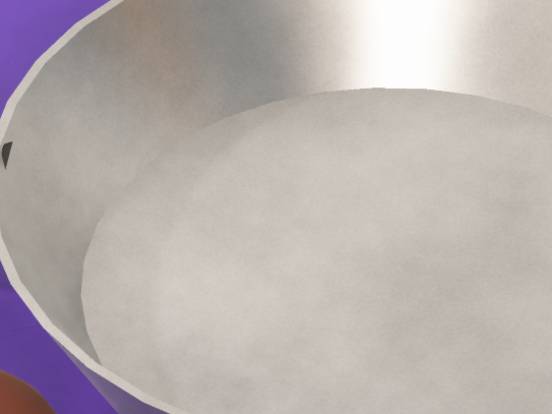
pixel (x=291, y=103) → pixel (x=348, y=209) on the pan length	0.2 feet
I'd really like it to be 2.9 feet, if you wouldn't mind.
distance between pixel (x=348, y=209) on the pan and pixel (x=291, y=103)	0.2 feet
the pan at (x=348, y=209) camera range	4.7 feet
